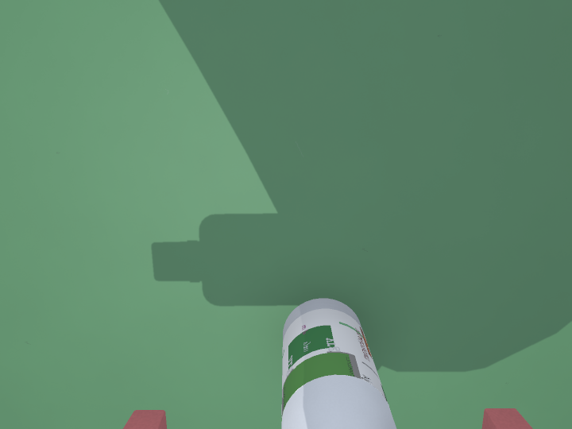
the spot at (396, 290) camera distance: 27.4 cm.
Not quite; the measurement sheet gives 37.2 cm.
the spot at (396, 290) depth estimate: 37.2 cm.
